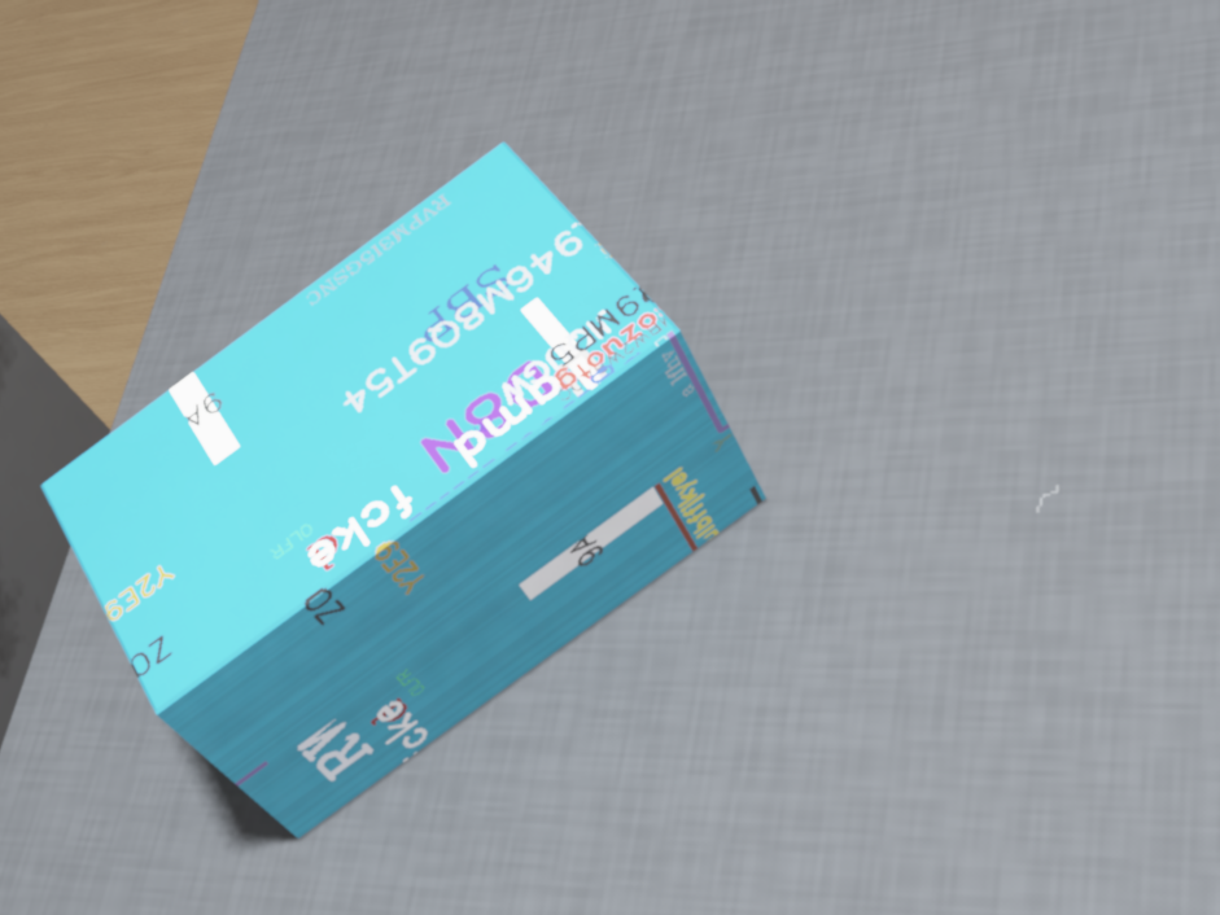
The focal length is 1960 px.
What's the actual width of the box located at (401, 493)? 133 mm
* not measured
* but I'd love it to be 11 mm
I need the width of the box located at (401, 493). 133 mm
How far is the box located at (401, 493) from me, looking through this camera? 408 mm
